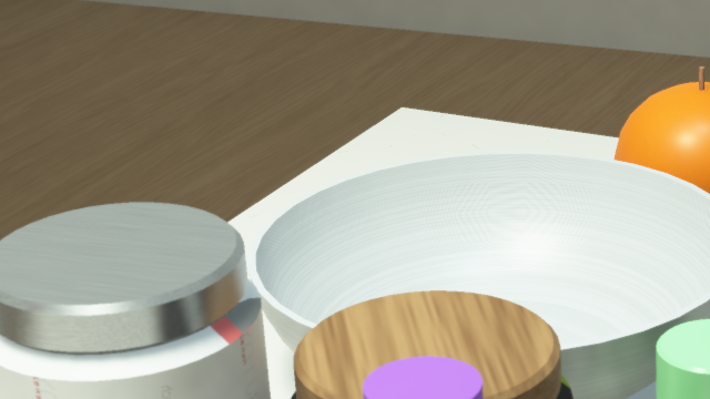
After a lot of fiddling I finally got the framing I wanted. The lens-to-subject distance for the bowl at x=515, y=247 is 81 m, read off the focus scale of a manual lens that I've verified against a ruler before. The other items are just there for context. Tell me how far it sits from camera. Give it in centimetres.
That 81 m doesn't fit this picture. I'd estimate 81 centimetres.
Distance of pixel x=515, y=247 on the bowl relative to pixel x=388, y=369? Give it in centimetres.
33.2 centimetres.
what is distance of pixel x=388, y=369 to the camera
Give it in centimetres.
48.5 centimetres.
